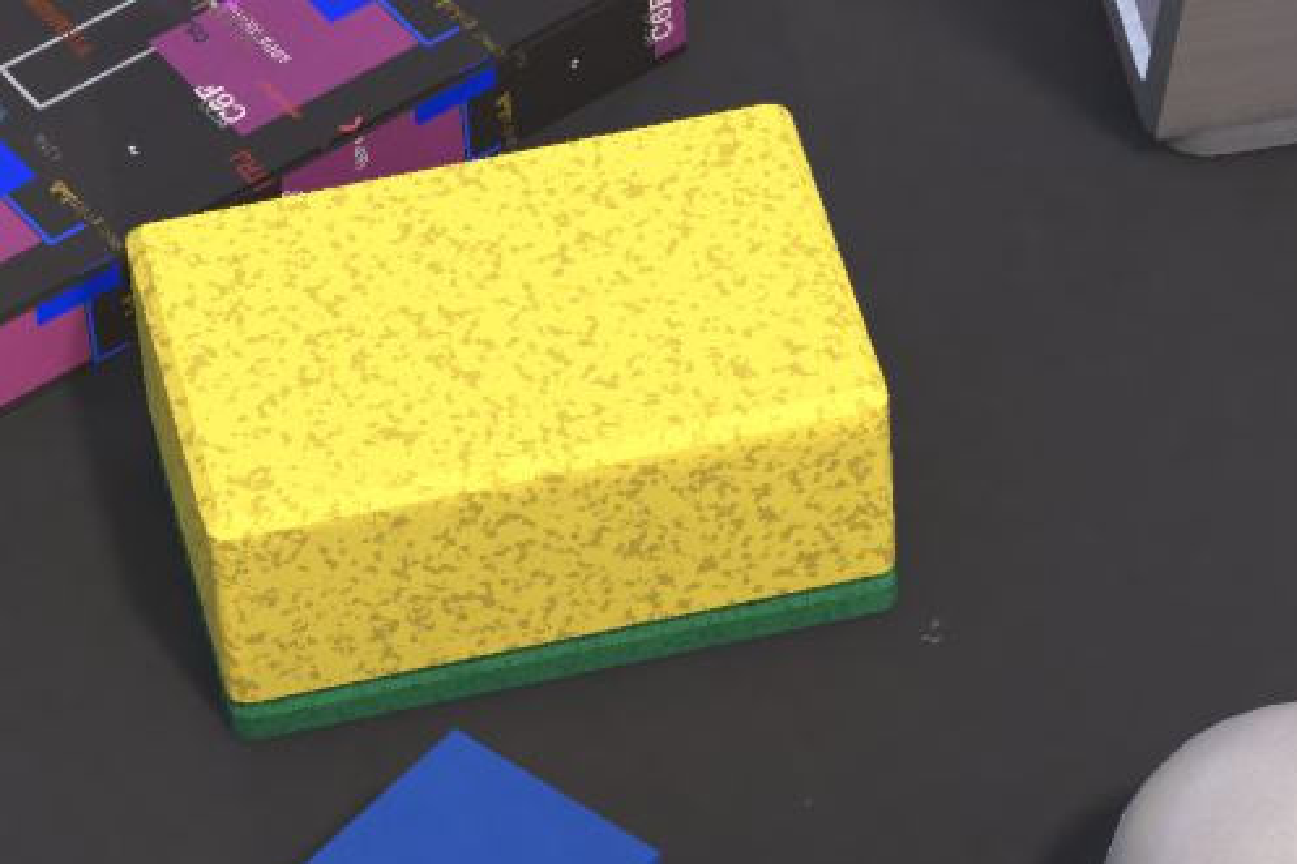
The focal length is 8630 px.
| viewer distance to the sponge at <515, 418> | 107 centimetres |
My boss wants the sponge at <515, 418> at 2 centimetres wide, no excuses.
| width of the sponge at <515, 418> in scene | 9 centimetres |
